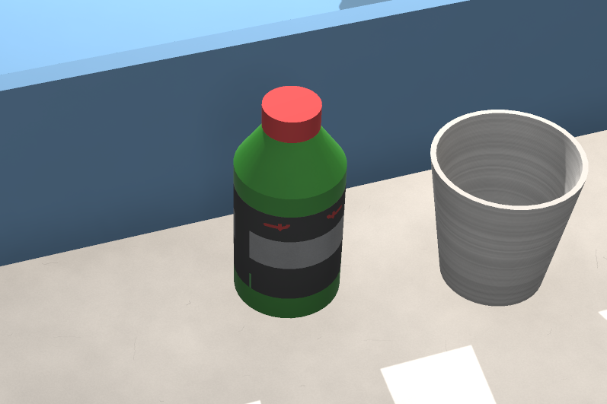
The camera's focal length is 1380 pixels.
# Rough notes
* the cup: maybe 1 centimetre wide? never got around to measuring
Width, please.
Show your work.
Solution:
Depth ~ 71.5 cm
Opposite edges: (432, 177), (562, 233)
Size in pixels = sqrt((562 - 432)**2 + (233 - 177)**2) = 142 px
Physical size = depth * size in pixels / focal length = 71.5 * 142 / 1380 = 7.4 cm
